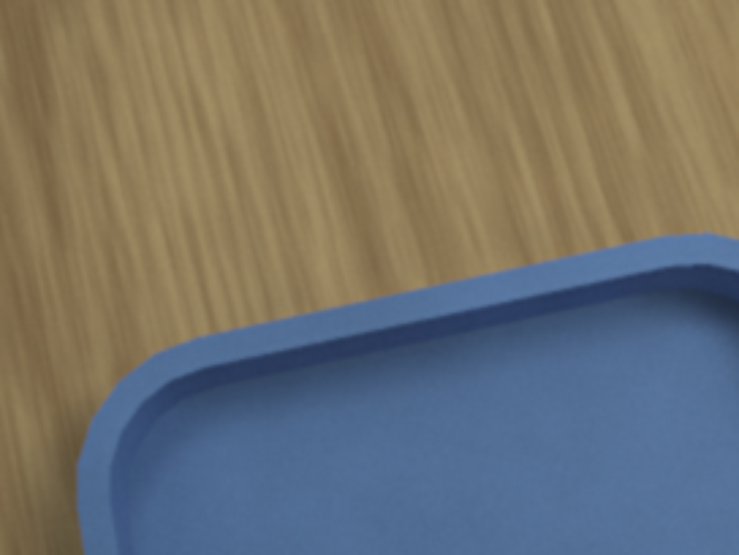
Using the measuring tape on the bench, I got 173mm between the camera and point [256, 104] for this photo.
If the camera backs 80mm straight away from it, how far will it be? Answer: 253mm
